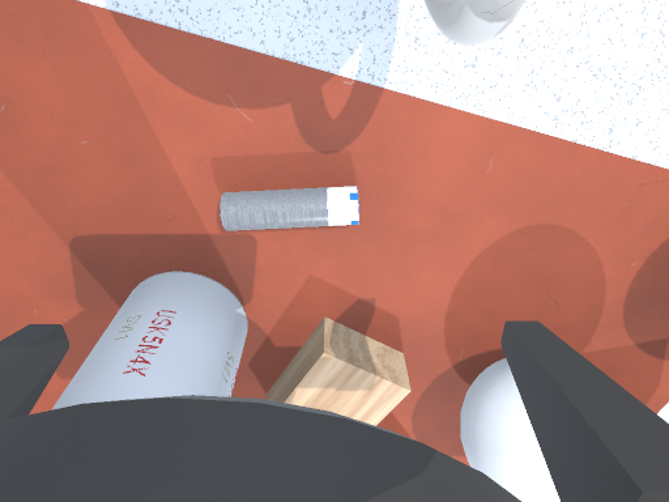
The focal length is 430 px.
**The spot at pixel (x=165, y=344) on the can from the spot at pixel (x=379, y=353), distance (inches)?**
3.7 in

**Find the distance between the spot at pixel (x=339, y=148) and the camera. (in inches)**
6.1 in

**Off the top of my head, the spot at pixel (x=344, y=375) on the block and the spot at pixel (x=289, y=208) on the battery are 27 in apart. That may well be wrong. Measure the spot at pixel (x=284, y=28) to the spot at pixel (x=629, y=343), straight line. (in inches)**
8.1 in

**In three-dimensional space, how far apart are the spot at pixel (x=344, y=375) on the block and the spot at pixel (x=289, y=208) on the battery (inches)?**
3 in

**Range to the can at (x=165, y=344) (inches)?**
5.6 in

